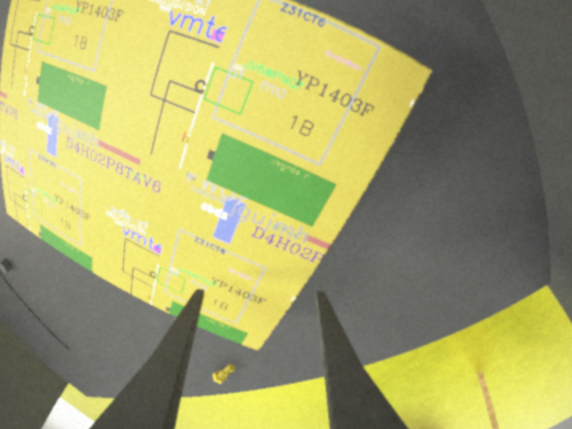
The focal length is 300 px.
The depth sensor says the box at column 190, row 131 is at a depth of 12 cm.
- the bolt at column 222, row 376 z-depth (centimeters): 27
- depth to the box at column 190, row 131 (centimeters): 12
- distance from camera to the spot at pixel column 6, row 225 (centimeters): 23
